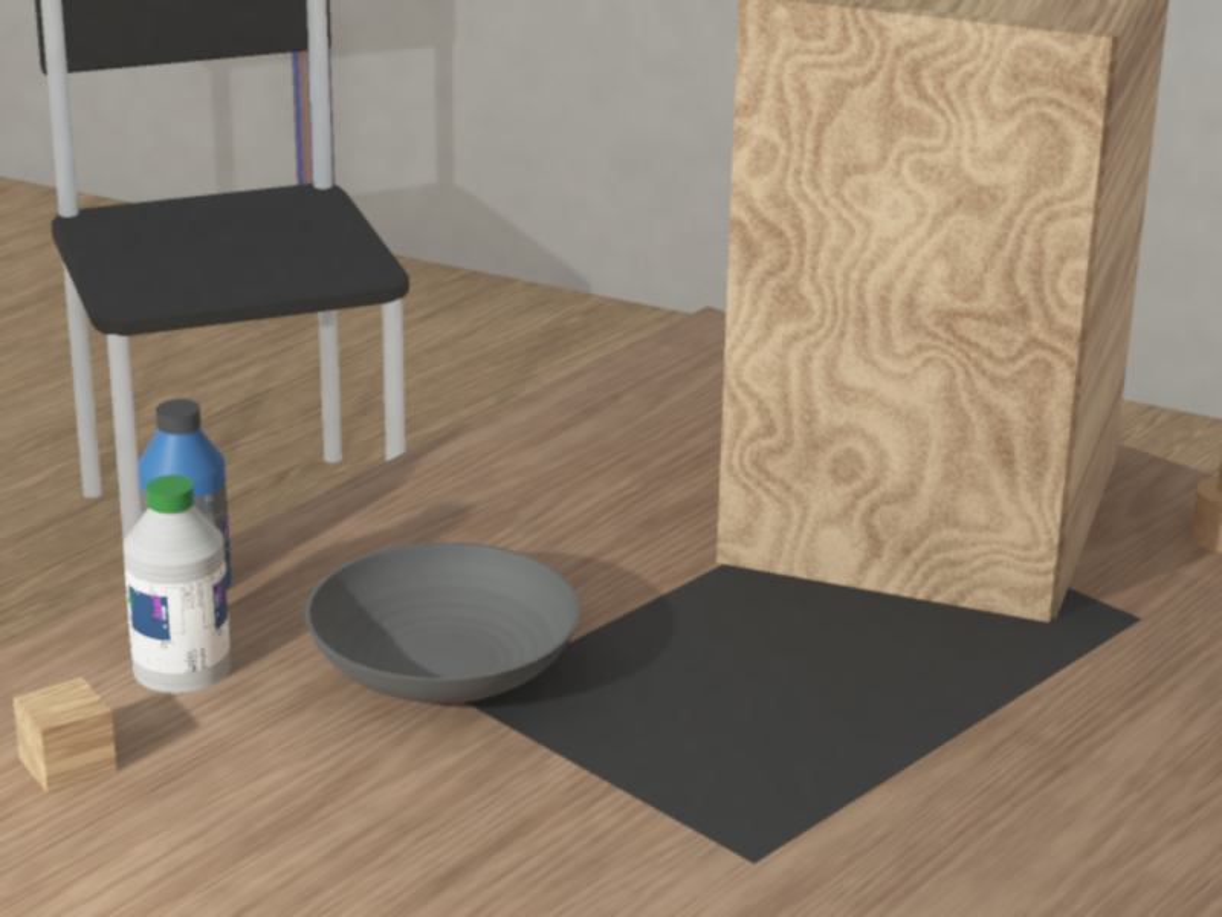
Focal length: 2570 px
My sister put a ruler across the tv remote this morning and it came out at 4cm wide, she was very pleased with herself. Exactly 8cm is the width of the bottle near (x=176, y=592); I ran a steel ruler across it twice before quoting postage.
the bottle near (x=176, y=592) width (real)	8cm
